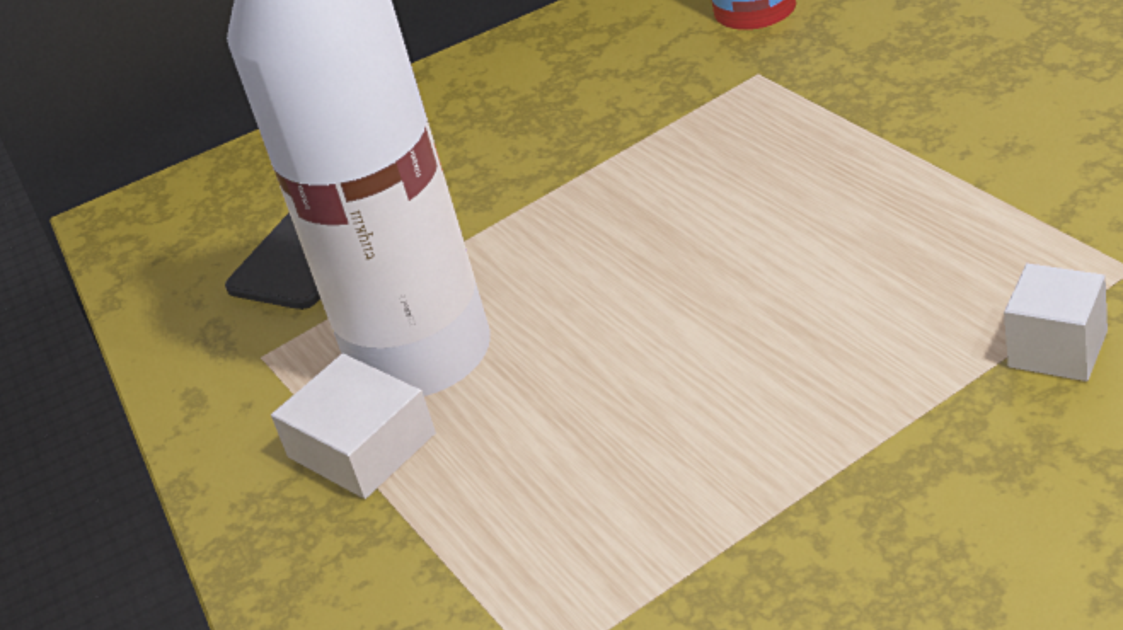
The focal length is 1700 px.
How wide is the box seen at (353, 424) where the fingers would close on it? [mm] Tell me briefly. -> The physical width of the box seen at (353, 424) comes out to 70mm.
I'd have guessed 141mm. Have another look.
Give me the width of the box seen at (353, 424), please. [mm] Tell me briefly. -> Edge to edge, the box seen at (353, 424) spans 70mm.
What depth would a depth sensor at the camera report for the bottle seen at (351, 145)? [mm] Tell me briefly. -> The camera sees the bottle seen at (351, 145) at a depth of 880mm.
